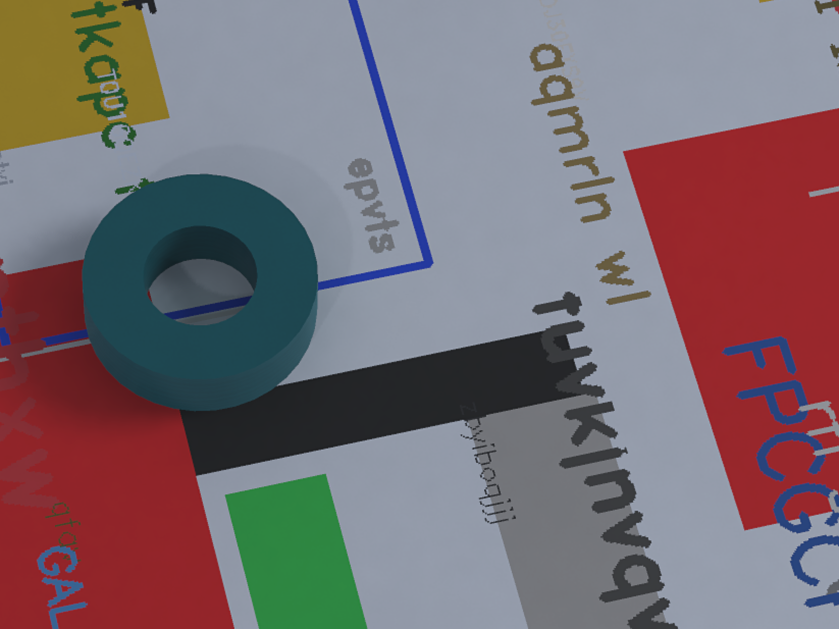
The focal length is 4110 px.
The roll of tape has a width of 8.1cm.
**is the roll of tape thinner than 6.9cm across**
No.

